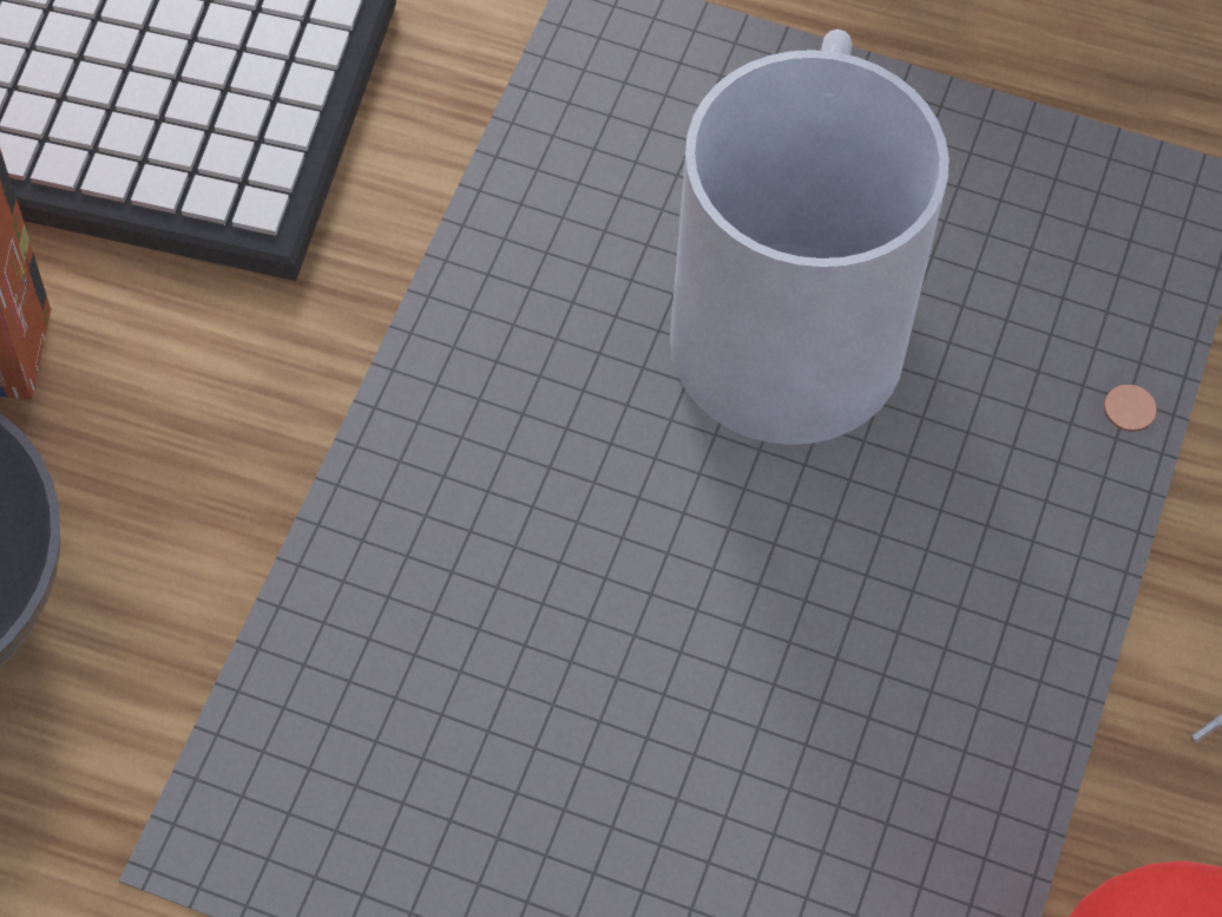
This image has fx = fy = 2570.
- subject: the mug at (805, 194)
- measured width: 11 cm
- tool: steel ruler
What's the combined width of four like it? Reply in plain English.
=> It works out to 44 cm.
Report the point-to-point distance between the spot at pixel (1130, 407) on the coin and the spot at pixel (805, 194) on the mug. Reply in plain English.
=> I get 18.7 cm.
